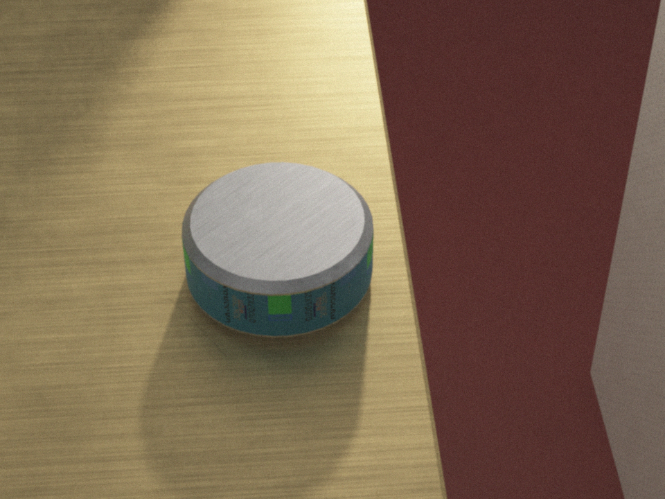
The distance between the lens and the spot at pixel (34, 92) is 0.738m.
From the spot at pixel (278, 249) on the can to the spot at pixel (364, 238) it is 0.038m.
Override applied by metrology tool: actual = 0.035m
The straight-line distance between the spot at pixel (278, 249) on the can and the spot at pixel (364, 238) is 0.035m.
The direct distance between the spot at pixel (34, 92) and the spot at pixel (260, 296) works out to 0.204m.
